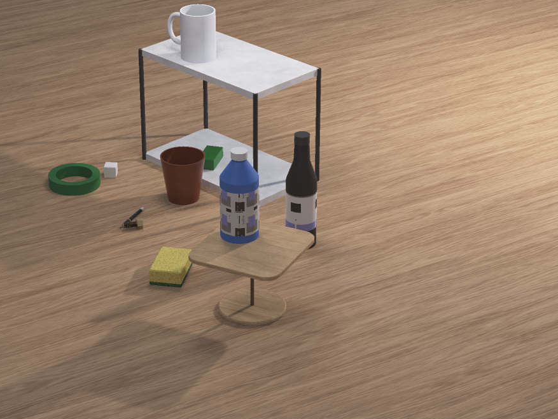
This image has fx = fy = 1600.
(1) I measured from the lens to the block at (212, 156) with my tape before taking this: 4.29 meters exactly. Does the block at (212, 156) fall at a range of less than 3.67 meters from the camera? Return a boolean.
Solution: False
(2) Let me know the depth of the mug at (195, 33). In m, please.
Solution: 4.12
